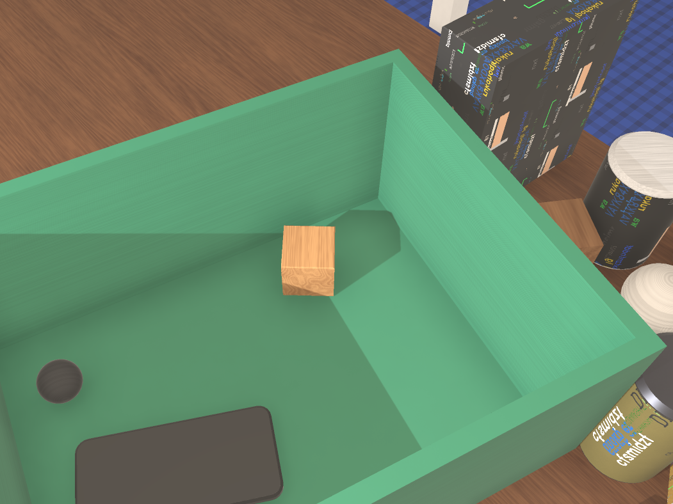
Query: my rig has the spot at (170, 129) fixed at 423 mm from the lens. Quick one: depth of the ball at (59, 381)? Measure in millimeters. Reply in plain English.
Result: The ball at (59, 381) has a depth from the camera of 447 mm.
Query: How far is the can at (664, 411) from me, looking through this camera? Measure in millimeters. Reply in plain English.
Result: The distance between the lens and the can at (664, 411) is 369 mm.
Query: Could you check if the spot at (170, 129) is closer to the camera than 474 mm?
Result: yes
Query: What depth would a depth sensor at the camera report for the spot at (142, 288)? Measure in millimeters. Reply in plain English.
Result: The camera is separated from the spot at (142, 288) by 517 mm.
